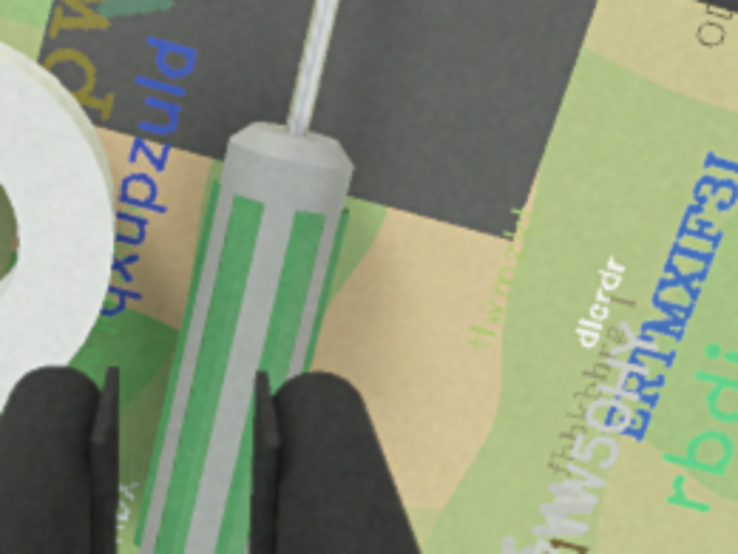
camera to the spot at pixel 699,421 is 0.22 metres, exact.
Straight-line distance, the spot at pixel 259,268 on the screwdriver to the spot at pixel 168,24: 0.042 metres.
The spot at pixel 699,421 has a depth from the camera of 0.22 metres.
